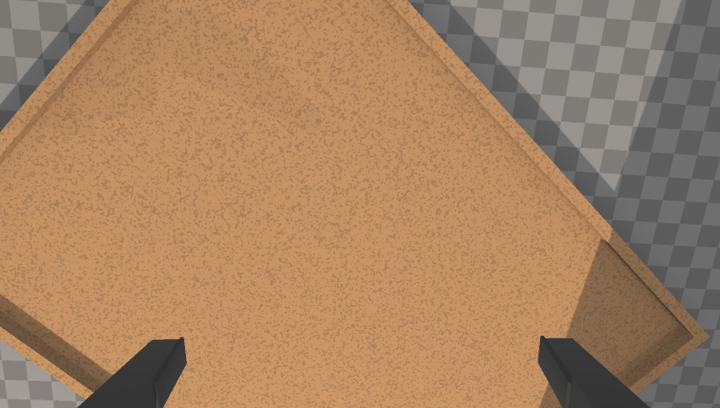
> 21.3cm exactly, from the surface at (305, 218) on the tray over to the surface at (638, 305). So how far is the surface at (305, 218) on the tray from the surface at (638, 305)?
Straight line: 21.3cm.
